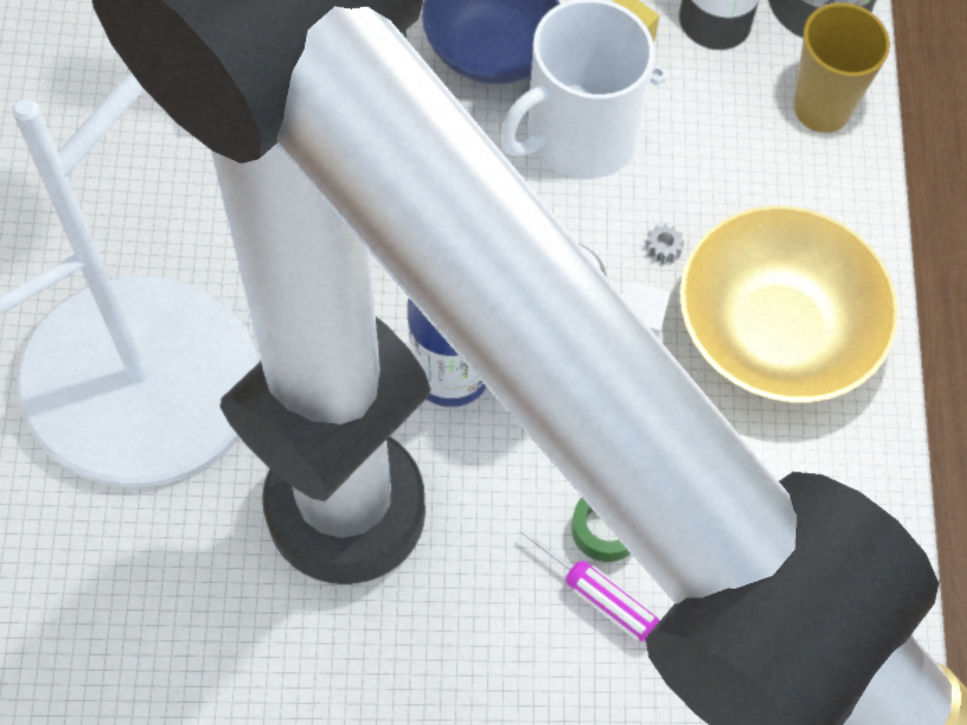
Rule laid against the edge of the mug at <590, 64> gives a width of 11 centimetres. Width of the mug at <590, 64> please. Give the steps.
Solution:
True span ≈ 11.0 cm (from the question)
There's nothing to calculate: the width is 11.0 cm.
